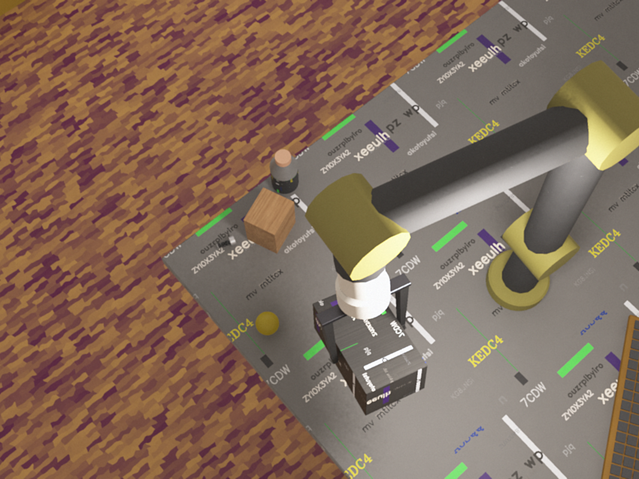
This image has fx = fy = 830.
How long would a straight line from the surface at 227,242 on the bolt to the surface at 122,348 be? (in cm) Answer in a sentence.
The Euclidean distance from the surface at 227,242 on the bolt to the surface at 122,348 measures 104.3 centimetres.

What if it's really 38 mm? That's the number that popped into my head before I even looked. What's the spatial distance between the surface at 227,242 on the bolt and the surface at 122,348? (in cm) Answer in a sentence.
Going straight from the surface at 227,242 on the bolt to the surface at 122,348 covers 104.3 centimetres.

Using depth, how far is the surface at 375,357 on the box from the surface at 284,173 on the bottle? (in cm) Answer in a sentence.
The Euclidean distance from the surface at 375,357 on the box to the surface at 284,173 on the bottle measures 51 centimetres.

